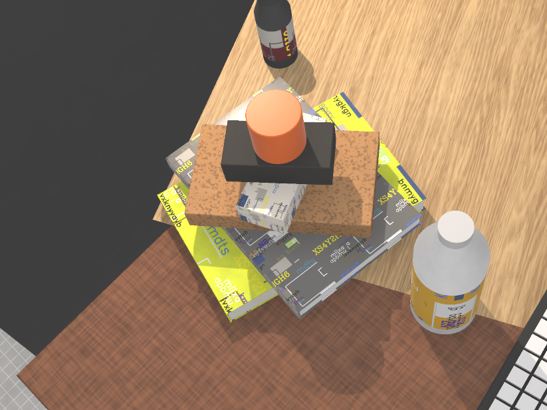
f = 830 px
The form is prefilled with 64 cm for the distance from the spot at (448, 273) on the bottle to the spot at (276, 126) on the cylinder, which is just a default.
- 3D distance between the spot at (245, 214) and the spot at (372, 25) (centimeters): 35
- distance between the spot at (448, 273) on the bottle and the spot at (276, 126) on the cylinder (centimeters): 20
